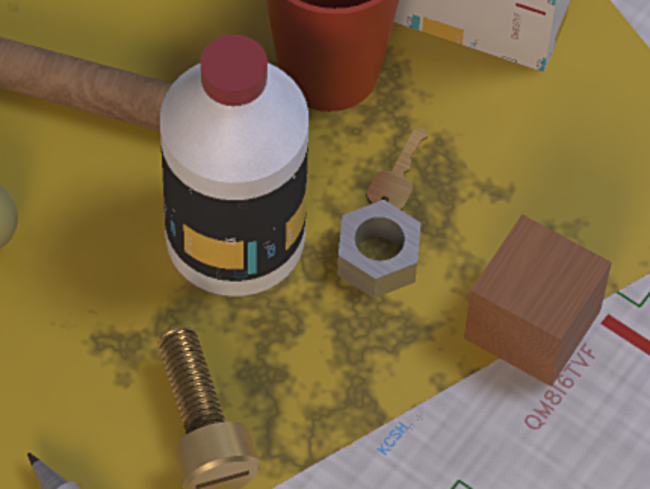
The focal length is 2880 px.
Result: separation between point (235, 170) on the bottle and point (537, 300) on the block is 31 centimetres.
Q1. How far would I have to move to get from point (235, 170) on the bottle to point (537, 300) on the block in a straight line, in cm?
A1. 31cm

